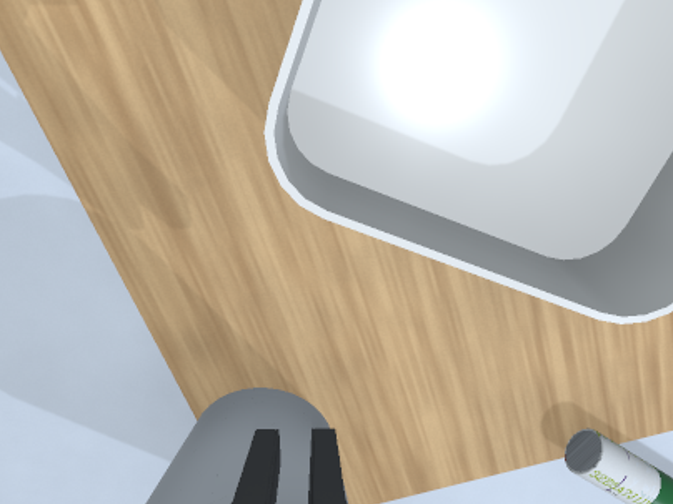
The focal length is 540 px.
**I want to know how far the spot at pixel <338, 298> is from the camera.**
About 7.4 inches.

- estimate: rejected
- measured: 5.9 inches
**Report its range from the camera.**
According to the information above, 5.9 inches.

